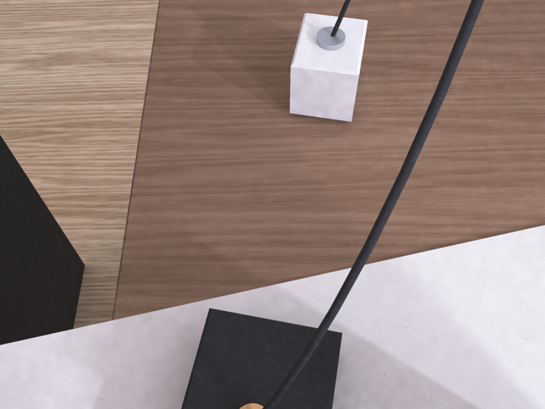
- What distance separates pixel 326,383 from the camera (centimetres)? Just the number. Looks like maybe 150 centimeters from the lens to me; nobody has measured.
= 31.3
